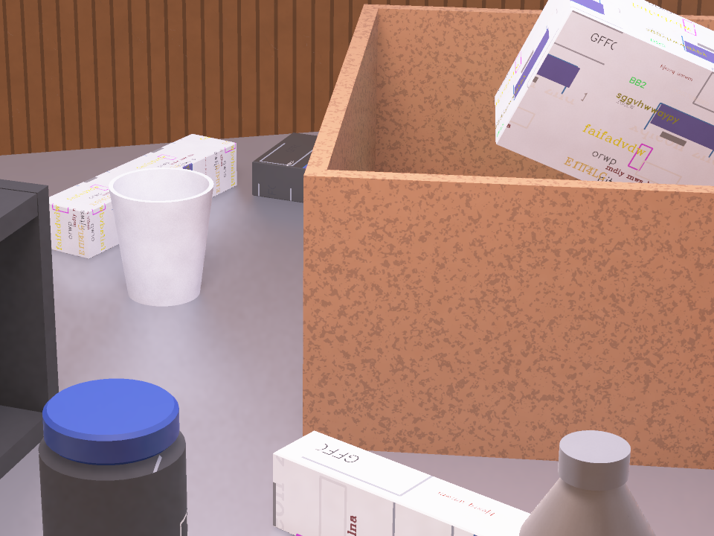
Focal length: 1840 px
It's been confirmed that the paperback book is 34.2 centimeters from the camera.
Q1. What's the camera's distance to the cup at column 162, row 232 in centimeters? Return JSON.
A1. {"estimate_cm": 125.5}

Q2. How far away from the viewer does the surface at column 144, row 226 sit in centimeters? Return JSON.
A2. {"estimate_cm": 125.4}

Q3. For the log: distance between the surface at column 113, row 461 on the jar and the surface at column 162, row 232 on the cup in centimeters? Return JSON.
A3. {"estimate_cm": 46.5}

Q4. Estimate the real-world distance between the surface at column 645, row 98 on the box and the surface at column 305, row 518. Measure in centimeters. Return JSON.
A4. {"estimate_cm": 35.5}

